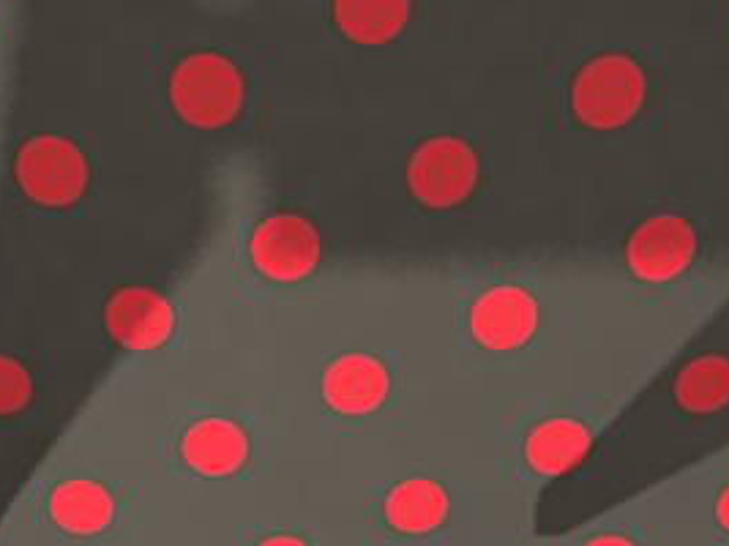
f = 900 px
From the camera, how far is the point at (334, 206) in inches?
Maybe 5.6 inches.
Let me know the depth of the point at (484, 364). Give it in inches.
The camera is 6 inches from the point at (484, 364).
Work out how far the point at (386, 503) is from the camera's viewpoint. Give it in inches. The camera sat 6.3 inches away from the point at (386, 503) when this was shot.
It's 6.3 inches away.
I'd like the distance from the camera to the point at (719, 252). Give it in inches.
The depth is 6 inches.
